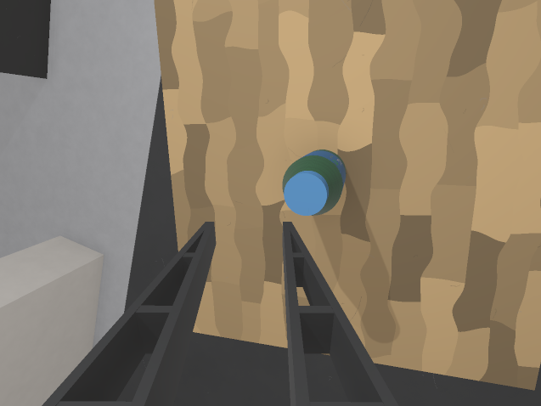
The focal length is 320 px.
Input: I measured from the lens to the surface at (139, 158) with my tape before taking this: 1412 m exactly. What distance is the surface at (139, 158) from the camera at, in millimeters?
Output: It looks closer to 1412 mm, so I'd double-check that 1412 m.
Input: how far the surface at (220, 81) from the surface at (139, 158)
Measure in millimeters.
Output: Somewhere around 1222 mm.
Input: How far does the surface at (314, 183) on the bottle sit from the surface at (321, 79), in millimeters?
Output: Around 125 mm, point to point.
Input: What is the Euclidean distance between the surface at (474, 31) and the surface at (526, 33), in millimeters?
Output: It's about 36 mm.
